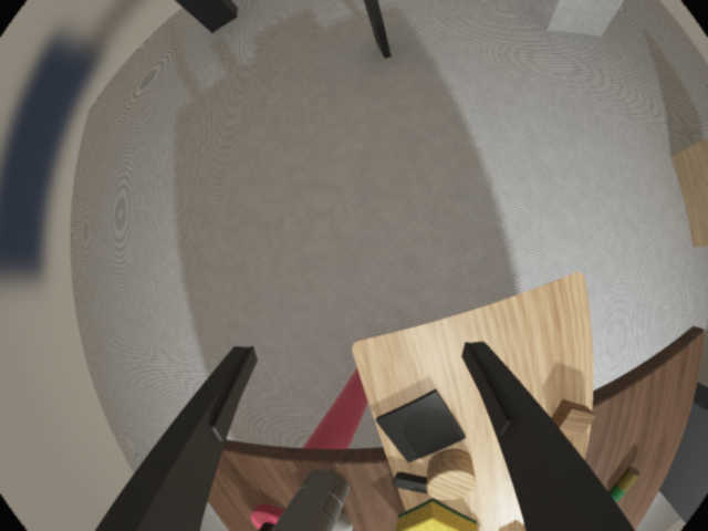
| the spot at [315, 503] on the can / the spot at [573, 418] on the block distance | 261mm |
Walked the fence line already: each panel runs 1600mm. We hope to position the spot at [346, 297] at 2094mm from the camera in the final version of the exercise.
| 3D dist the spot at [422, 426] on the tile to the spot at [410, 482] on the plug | 76mm |
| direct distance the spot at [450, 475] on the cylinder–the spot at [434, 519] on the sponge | 81mm |
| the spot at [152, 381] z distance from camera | 1614mm |
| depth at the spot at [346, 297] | 1177mm |
